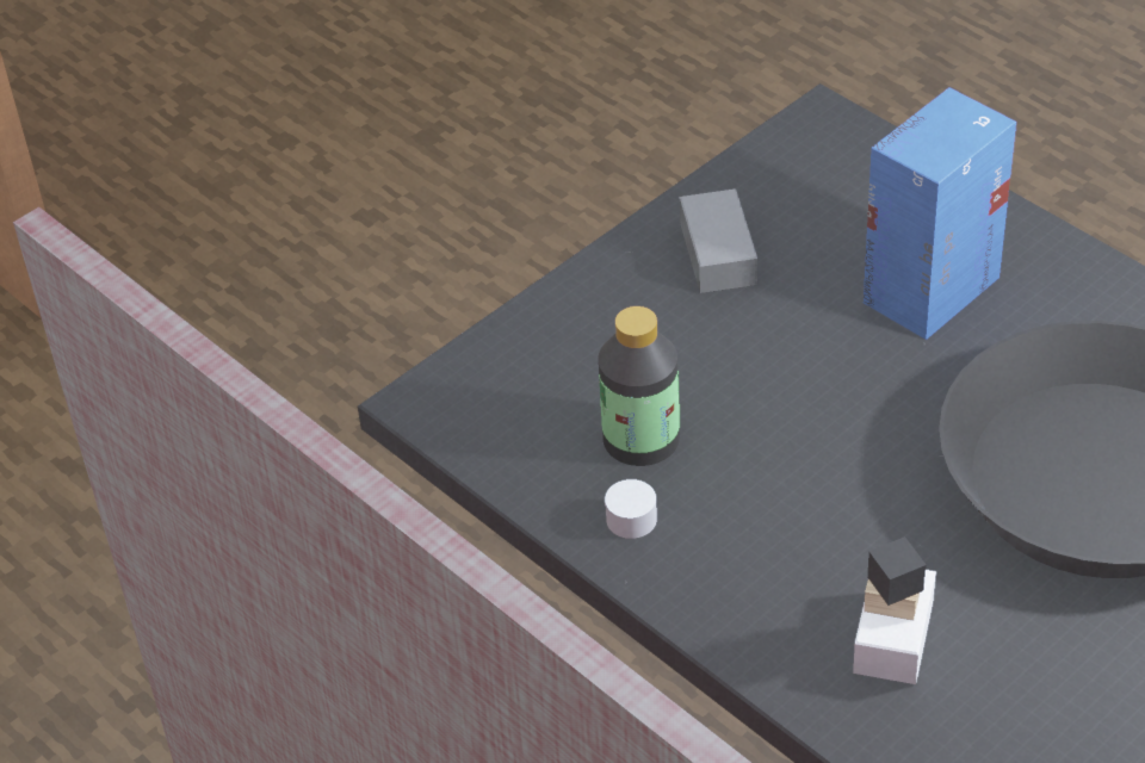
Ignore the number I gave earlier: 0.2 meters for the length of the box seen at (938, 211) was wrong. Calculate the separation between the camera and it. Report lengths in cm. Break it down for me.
True span ≈ 19.3 cm
Endpoints: (921, 336), (948, 88)
Span in pixels = √((948 − 921)² + (336 − 88)²) = 249 px
Focal length ≈ 2350 px
Depth = focal length × true span / span in pixels = 2350 × 19.3 / 249 = 182.1 cm
